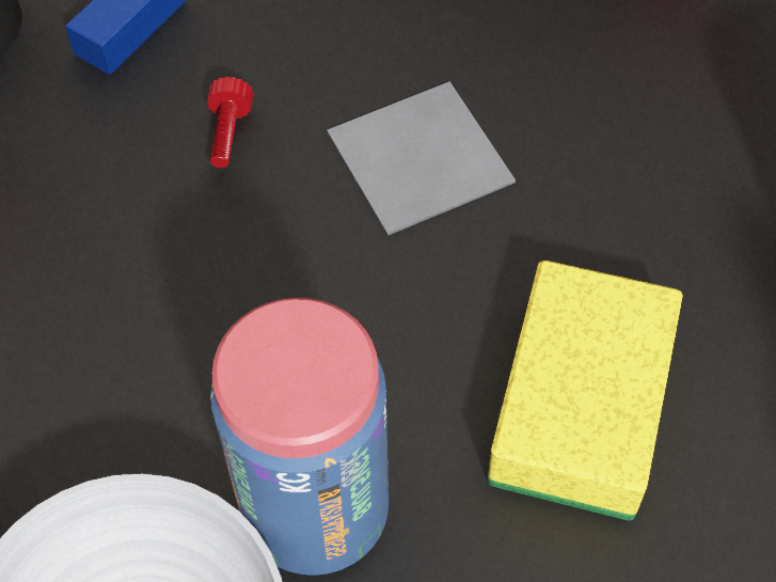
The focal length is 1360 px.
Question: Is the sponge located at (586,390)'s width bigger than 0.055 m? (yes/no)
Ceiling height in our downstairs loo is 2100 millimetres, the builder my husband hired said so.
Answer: Yes.

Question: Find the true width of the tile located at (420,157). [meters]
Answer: About 0.074 m.

